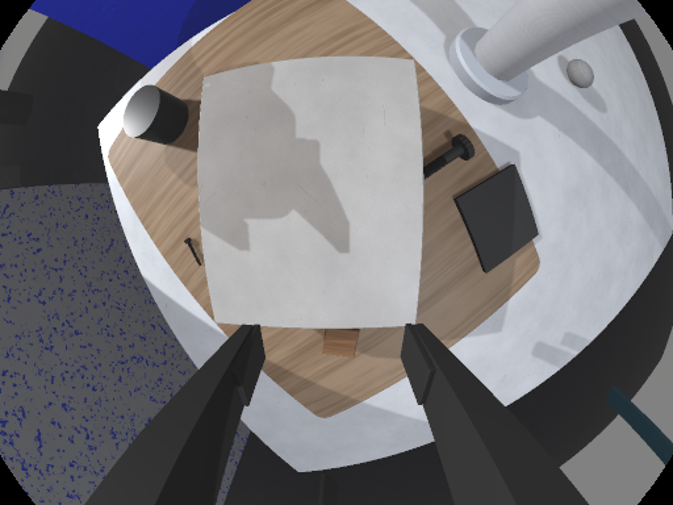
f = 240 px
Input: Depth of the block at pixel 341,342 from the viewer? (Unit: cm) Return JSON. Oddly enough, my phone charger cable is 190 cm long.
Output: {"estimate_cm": 20.3}
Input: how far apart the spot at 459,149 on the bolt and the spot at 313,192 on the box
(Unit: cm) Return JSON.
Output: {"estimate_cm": 13.5}
